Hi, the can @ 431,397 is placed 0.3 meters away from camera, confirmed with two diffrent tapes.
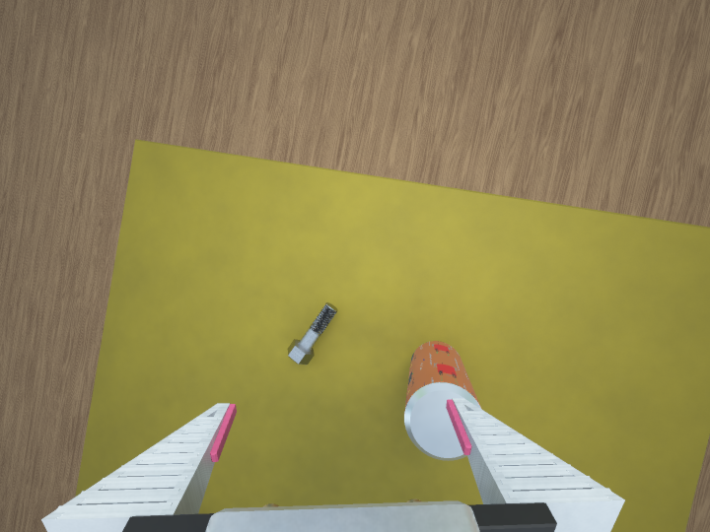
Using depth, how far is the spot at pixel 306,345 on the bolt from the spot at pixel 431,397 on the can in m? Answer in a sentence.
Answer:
Taking depth into account, the spot at pixel 306,345 on the bolt and the spot at pixel 431,397 on the can are 0.23 meters apart.
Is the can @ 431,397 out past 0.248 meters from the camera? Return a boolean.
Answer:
true
